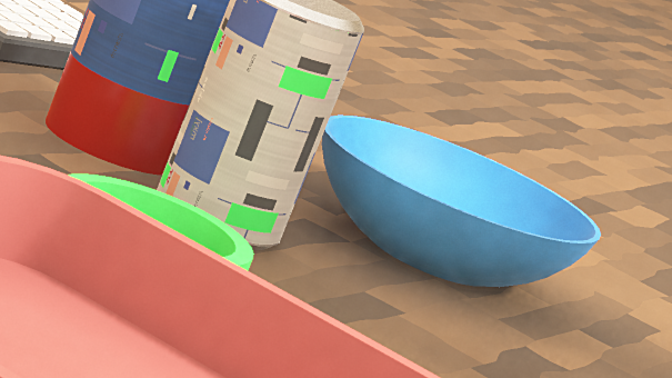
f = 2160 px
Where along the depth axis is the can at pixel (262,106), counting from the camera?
1022 mm

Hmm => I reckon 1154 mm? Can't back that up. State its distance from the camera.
1022 mm

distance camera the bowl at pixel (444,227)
1091 mm

